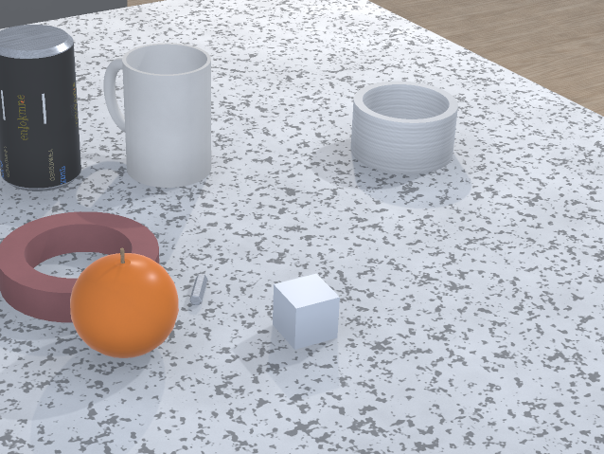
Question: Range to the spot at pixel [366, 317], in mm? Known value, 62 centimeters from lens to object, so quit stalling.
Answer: 620

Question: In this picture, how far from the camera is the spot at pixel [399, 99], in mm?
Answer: 805

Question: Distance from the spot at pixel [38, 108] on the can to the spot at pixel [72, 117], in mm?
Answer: 25

